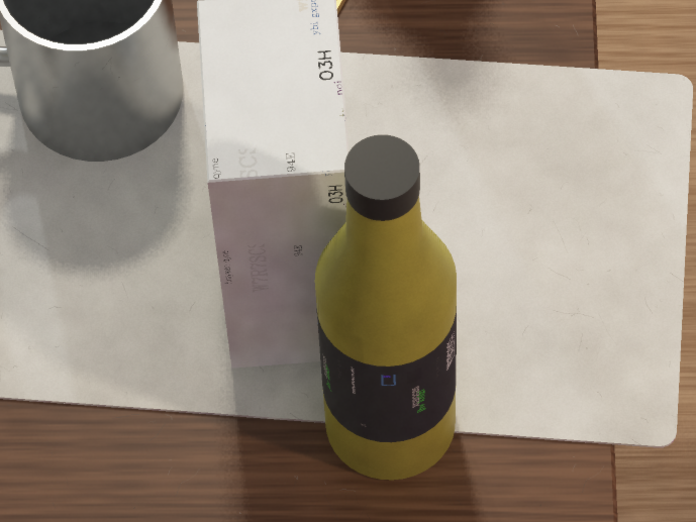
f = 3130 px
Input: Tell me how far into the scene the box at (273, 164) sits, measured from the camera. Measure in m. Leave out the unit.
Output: 1.31
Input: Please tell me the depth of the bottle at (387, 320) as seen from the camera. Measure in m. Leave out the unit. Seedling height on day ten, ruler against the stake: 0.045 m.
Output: 1.3
